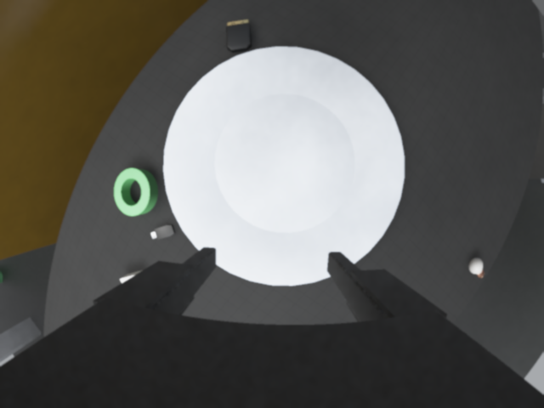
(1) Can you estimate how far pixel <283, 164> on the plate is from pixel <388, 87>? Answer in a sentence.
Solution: Going straight from pixel <283, 164> on the plate to pixel <388, 87> covers 0.165 m.
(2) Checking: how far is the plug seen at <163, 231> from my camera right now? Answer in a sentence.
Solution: The camera is separated from the plug seen at <163, 231> by 0.243 m.
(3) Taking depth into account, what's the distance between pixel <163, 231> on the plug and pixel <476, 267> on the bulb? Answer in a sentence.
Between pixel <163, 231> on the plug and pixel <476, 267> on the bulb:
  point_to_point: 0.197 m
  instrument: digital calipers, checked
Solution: Between pixel <163, 231> on the plug and pixel <476, 267> on the bulb, the distance is 0.197 m.
